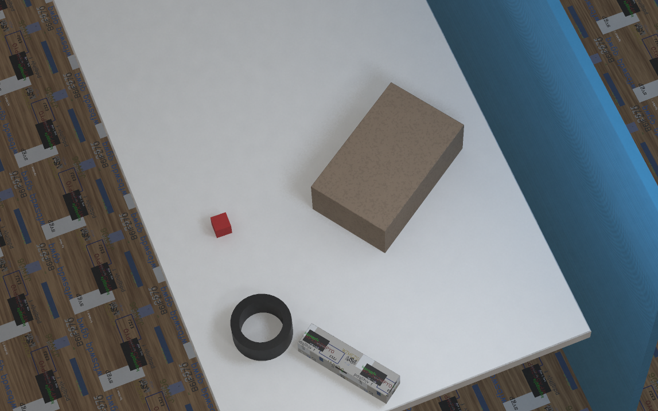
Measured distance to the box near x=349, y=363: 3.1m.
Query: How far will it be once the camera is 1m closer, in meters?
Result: 2.1m
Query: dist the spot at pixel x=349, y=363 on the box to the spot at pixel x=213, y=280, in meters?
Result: ~0.26m
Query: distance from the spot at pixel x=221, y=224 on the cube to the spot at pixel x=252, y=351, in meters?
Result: ~0.22m
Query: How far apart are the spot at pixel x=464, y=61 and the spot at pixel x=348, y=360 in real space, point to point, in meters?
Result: ~0.87m
